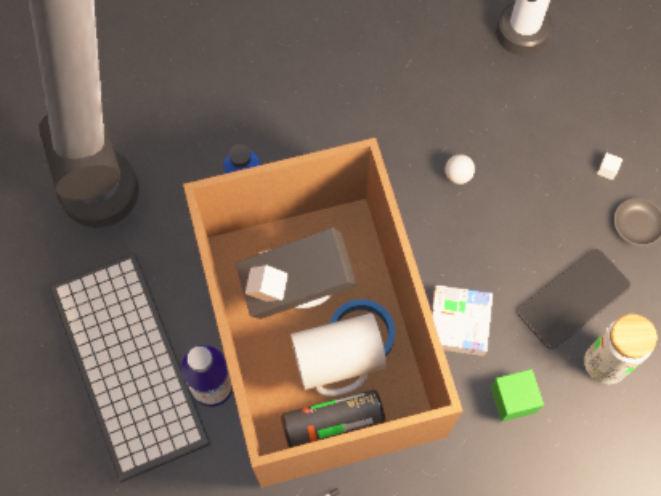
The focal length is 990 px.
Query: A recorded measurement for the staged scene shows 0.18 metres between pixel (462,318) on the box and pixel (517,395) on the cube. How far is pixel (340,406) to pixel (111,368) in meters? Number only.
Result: 0.44
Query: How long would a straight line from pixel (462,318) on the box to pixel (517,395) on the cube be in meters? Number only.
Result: 0.18
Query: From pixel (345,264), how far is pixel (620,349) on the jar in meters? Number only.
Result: 0.49
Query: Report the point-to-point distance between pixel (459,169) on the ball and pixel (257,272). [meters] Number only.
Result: 0.49
